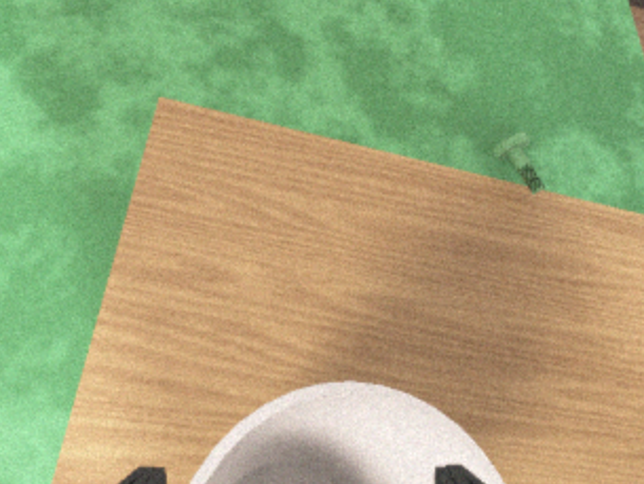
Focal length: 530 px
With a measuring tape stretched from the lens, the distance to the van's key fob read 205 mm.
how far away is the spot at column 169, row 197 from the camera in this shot ~243 mm
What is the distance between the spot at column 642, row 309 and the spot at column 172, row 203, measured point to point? ~253 mm
